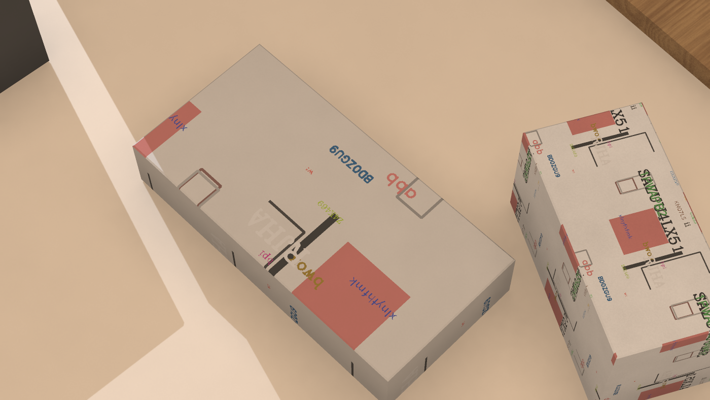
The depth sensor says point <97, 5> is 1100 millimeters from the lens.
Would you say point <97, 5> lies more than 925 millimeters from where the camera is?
Yep.

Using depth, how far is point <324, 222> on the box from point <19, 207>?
227 millimeters.

